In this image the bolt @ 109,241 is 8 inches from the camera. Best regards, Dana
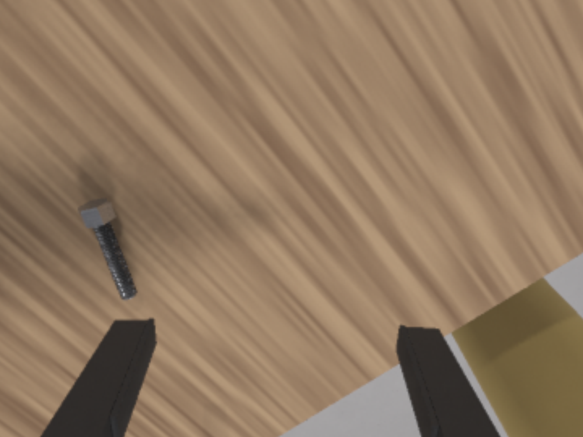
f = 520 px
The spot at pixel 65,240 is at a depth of 8.3 inches.
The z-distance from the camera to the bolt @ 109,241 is 8 inches.
